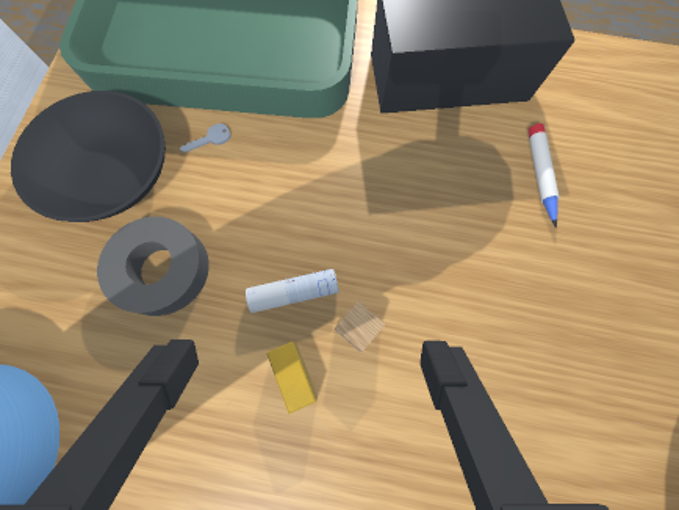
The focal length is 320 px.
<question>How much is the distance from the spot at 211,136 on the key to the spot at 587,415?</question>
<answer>35.9 centimetres</answer>
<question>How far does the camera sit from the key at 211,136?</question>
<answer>27.9 centimetres</answer>
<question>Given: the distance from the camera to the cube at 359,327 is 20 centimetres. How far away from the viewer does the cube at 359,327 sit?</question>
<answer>20 centimetres</answer>
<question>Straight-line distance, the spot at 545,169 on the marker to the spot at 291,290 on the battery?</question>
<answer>21.3 centimetres</answer>
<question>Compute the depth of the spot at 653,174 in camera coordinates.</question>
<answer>26.1 centimetres</answer>
